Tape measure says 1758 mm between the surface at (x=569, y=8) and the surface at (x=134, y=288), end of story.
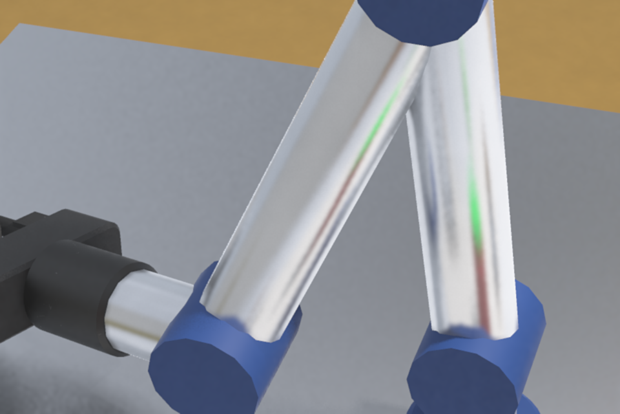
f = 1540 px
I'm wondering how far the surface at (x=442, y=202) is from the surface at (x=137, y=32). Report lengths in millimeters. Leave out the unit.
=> 1751
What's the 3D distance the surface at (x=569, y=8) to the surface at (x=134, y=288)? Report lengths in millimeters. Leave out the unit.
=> 1758
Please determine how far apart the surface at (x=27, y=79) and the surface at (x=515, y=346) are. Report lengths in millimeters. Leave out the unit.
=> 454
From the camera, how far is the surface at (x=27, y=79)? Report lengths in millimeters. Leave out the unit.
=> 991
